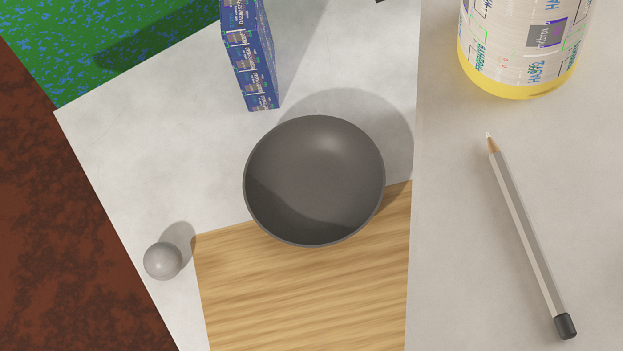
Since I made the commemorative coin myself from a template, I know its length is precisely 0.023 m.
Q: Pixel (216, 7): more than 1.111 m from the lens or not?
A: yes
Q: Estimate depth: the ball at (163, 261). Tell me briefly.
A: The distance between the lens and the ball at (163, 261) is 0.975 m.
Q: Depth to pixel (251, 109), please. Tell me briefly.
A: Relative to the camera, pixel (251, 109) sits at a depth of 1.077 m.
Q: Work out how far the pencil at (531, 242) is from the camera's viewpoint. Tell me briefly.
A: The pencil at (531, 242) has a depth from the camera of 0.436 m.
